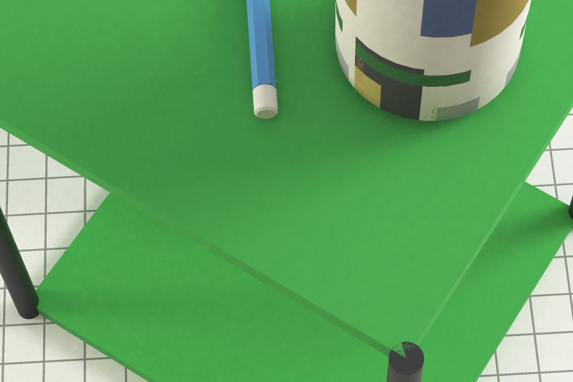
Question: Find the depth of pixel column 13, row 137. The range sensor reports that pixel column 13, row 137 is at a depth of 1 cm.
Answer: About 1.013 meters, going by the photo. Is 1 cm a typo?

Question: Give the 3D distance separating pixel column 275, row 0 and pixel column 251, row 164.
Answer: ~0.082 meters.

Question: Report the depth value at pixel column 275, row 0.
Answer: ~0.732 meters.

